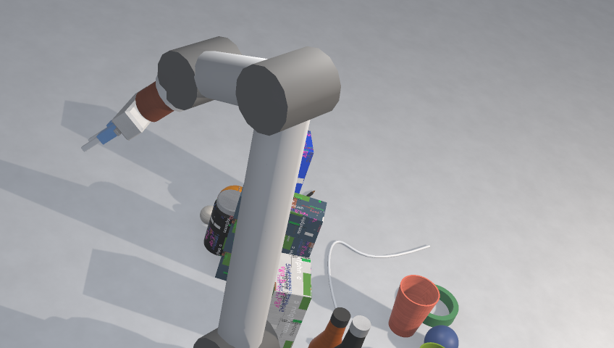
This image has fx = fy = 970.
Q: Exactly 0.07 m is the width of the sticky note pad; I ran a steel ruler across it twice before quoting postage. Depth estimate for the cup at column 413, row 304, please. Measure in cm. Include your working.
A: True size: about 6.7 cm
Endpoints: (395, 298), (427, 314)
Size in pixels = sqrt((427 - 395)^2 + (314 - 298)^2) = 36 px
Distance from the camera = focal length * true size / size in pixels = 970 * 6.7 / 36 = 180.5 cm
